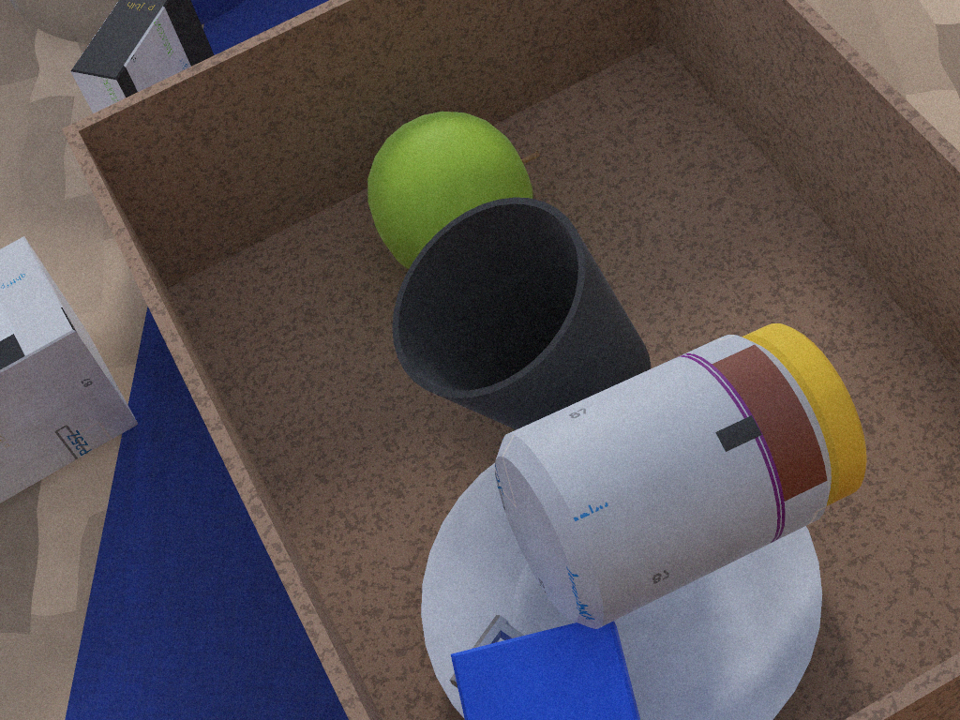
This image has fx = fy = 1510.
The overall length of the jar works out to 12.9cm.
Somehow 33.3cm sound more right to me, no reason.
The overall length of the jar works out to 12.9cm.
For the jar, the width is 7.3cm.
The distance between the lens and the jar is 50.7cm.
